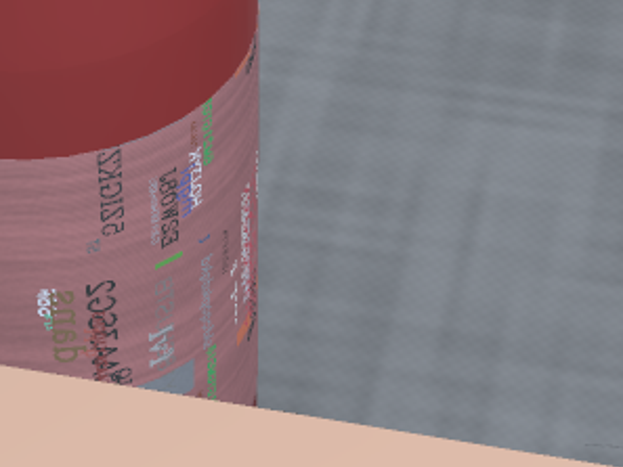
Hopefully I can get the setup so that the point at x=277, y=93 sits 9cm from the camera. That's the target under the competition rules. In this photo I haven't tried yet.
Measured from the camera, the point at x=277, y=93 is 45cm away.
